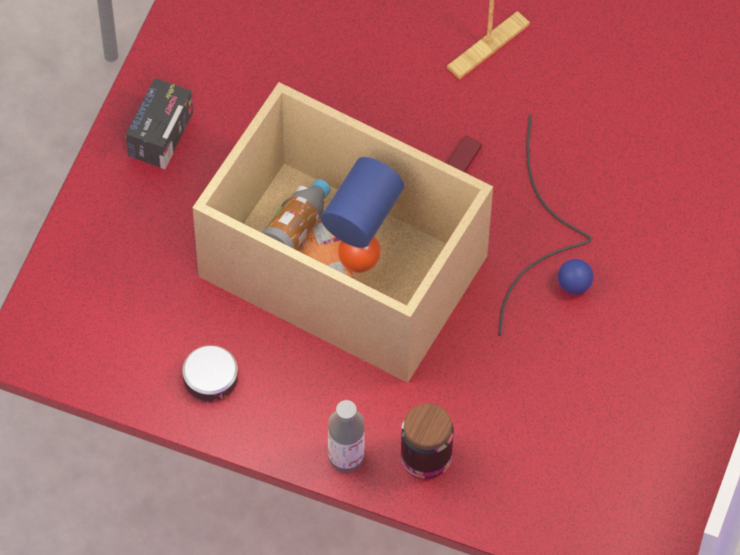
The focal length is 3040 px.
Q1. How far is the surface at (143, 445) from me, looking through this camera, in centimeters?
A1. 558cm

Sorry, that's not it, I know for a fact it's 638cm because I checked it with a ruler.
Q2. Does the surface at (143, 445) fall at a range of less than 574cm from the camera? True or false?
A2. False

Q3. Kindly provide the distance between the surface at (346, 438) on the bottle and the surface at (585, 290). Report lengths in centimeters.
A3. 56cm

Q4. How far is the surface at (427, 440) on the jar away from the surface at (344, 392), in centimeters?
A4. 25cm

